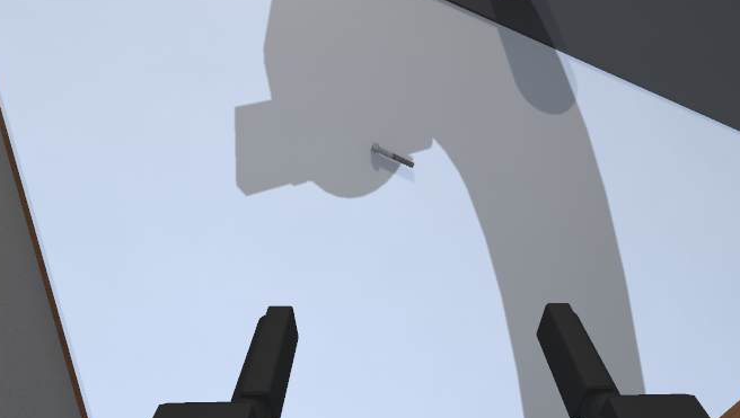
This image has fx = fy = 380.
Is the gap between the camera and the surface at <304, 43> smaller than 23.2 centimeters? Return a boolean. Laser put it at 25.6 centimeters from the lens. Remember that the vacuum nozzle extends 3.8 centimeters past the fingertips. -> false
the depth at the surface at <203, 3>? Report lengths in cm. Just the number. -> 24.5
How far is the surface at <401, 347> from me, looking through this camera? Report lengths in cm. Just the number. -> 22.5
